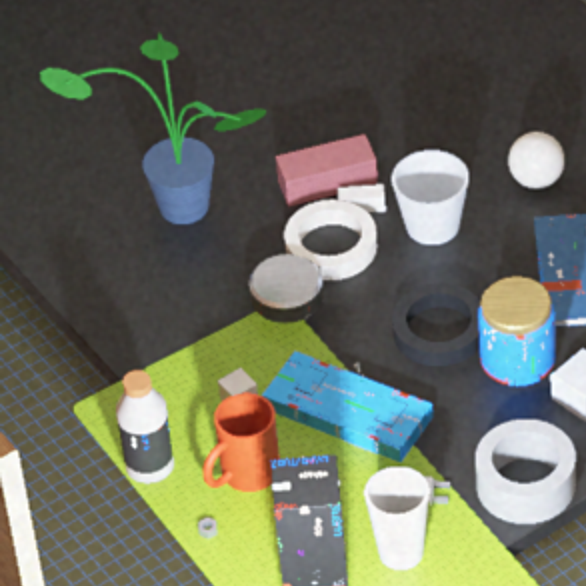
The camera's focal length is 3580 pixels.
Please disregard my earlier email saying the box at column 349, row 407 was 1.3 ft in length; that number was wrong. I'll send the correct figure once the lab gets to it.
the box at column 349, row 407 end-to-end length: 0.6 ft
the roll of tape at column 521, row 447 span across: 0.4 ft
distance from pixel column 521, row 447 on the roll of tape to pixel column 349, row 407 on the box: 0.7 ft
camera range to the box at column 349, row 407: 13.3 ft
